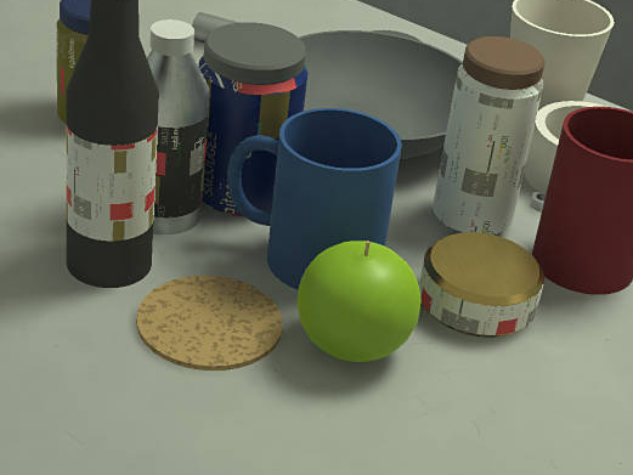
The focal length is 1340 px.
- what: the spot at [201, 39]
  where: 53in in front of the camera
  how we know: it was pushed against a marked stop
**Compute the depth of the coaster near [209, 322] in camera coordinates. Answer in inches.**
38.5in

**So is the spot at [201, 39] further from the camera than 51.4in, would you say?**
yep

